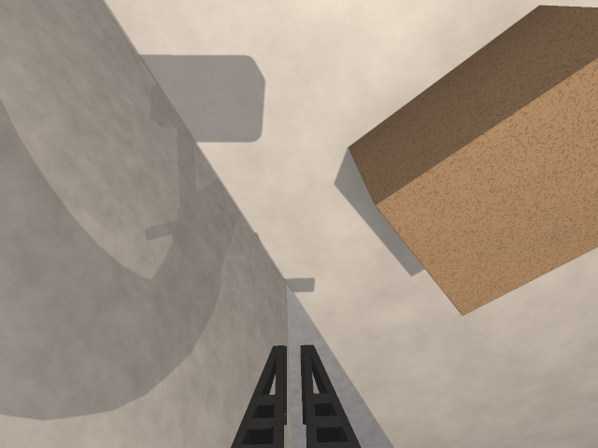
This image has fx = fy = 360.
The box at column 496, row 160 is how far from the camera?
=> approx. 18.8 cm
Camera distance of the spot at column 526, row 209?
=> approx. 20.5 cm
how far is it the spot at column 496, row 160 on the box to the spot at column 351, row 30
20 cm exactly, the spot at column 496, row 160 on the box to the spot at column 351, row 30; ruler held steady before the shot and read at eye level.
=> 20 cm
